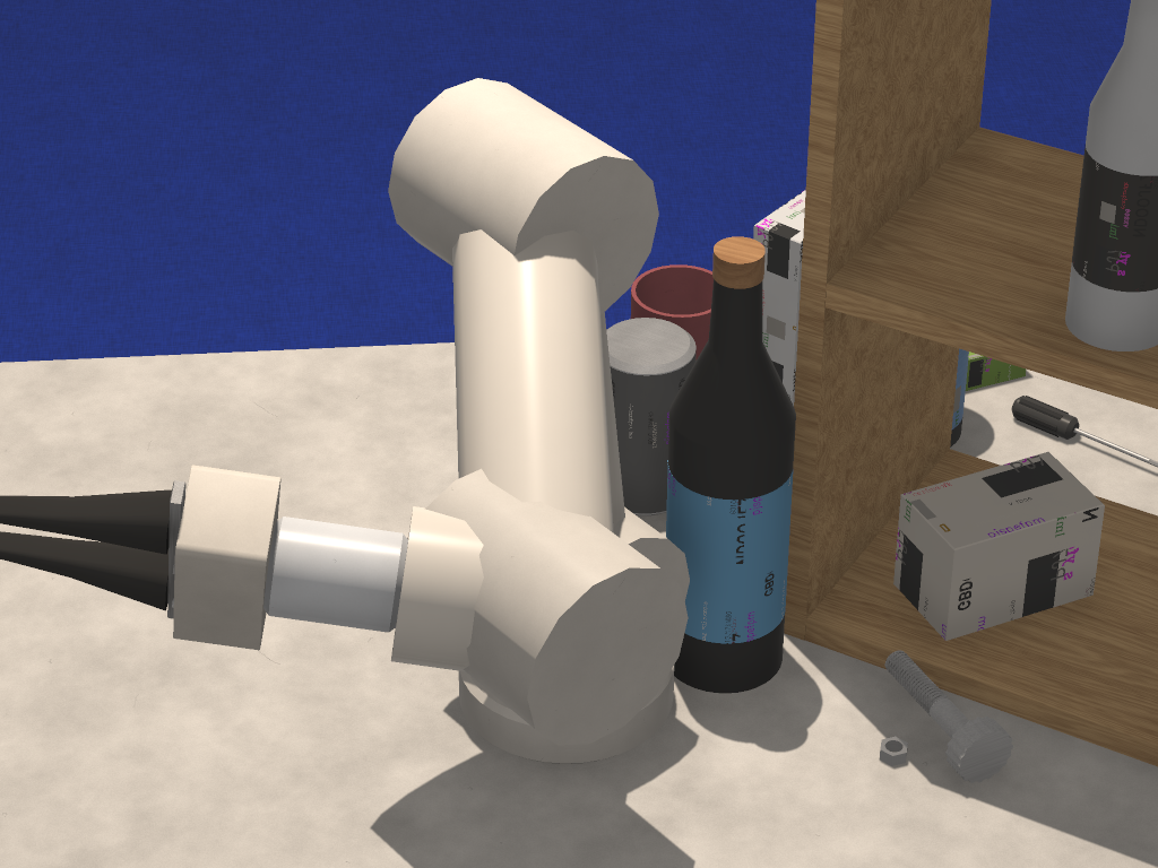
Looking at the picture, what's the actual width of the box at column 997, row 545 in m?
0.1 m
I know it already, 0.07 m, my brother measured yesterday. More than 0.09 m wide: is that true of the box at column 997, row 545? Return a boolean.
false
